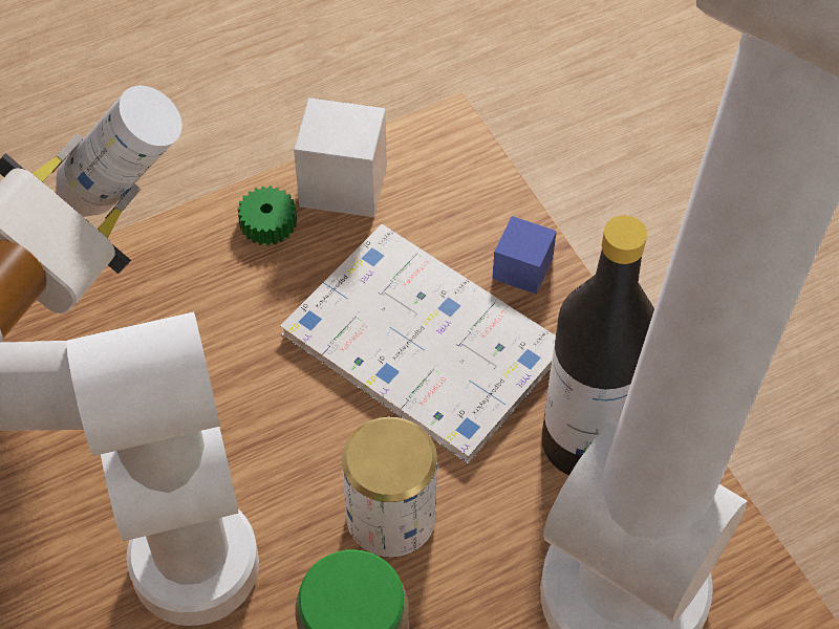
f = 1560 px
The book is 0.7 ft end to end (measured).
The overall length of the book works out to 0.7 ft.
